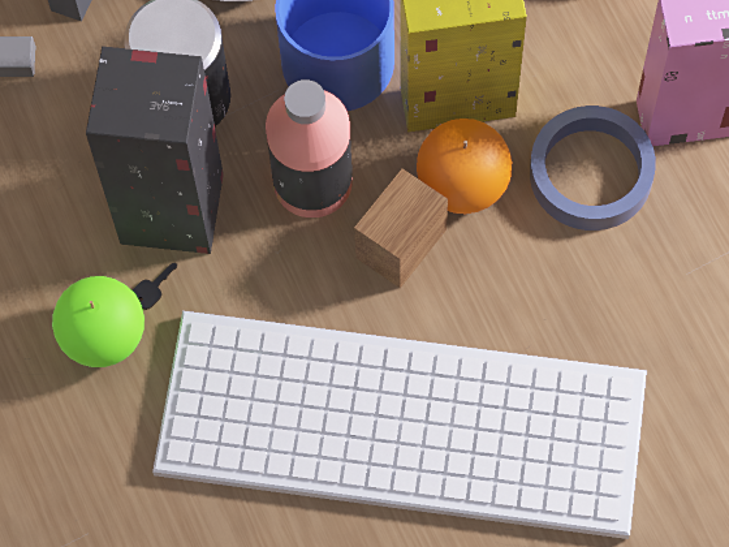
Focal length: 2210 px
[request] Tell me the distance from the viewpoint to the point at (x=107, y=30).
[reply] 180 cm
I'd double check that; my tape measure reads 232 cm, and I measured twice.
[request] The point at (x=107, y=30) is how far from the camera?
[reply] 232 cm
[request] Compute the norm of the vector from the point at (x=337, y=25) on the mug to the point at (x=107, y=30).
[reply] 24 cm
